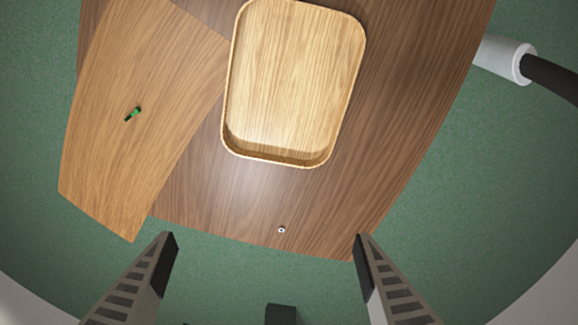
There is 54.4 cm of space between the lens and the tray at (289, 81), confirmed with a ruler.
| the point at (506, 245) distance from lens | 227.3 cm |
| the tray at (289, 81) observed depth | 54.4 cm |
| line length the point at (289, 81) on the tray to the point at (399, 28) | 27.1 cm |
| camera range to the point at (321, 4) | 46 cm |
